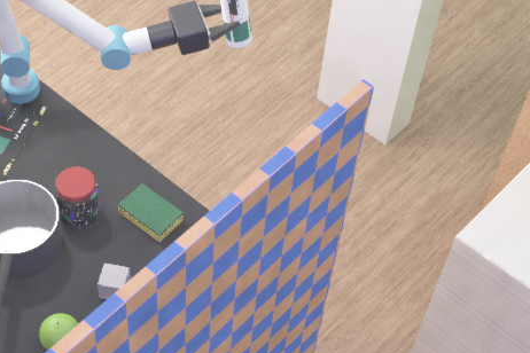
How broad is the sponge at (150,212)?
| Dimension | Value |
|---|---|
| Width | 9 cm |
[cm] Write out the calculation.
Real size = 9.0 cm (given)
No estimate is needed, so the answer is 9.0 cm.
